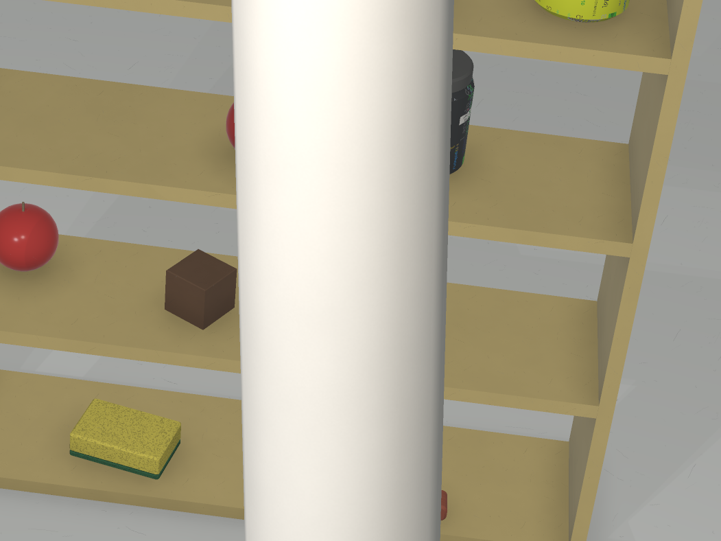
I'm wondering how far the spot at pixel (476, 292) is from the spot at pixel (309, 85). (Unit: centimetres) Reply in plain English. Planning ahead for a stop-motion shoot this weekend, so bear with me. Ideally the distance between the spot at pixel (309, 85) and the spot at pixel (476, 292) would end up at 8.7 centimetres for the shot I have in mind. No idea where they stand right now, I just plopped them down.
About 146.2 centimeters apart.

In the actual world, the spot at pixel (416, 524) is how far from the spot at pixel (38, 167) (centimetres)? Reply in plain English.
About 120.7 centimeters apart.

